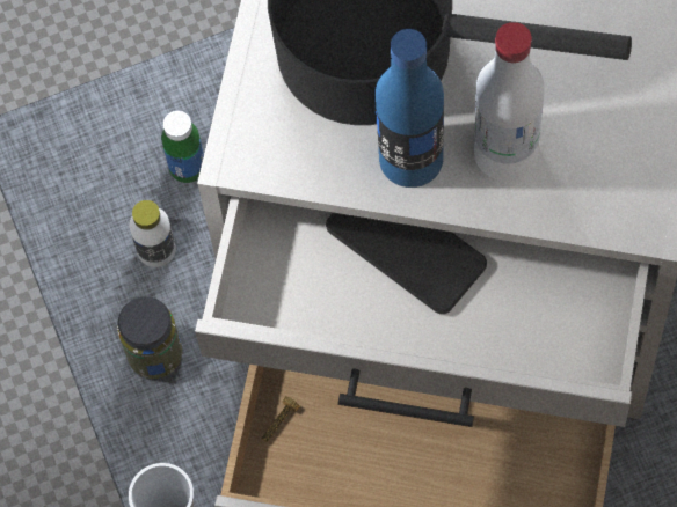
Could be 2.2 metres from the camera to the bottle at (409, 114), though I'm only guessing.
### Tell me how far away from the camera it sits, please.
The camera sees the bottle at (409, 114) at a depth of 2 metres.

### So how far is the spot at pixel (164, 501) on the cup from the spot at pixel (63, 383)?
The straight-line distance between the spot at pixel (164, 501) on the cup and the spot at pixel (63, 383) is 1 metre.

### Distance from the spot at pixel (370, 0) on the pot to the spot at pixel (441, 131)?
Measured point to point, the spot at pixel (370, 0) on the pot and the spot at pixel (441, 131) are 0.2 metres apart.

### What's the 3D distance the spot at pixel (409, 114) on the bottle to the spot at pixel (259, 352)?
The vector from the spot at pixel (409, 114) on the bottle to the spot at pixel (259, 352) has a length of 0.3 metres.

